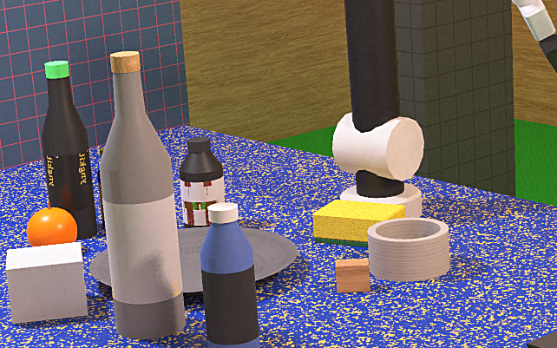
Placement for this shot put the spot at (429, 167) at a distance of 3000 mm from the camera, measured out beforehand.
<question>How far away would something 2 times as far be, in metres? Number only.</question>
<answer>6</answer>
